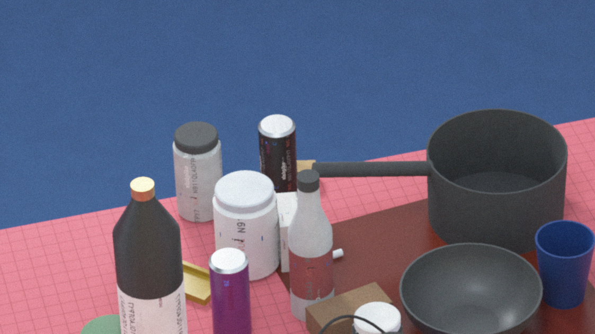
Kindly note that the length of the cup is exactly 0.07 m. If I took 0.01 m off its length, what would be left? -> 0.06 m
